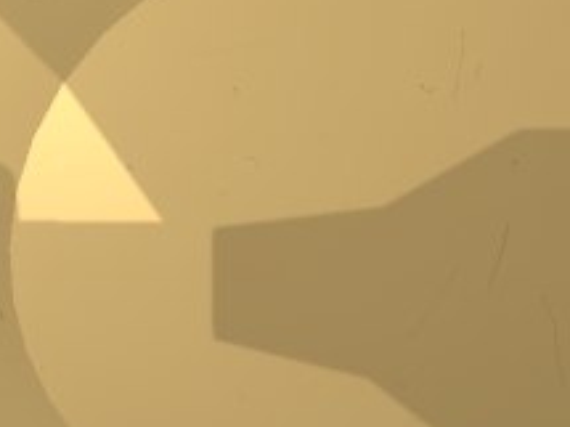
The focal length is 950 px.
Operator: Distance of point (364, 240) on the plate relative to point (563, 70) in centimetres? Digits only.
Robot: 3.3
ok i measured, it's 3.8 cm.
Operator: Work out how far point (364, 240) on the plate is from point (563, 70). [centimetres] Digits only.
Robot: 3.8
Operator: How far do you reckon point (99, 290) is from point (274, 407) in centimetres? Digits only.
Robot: 3.7
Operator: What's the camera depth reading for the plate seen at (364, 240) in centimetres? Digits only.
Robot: 15.3
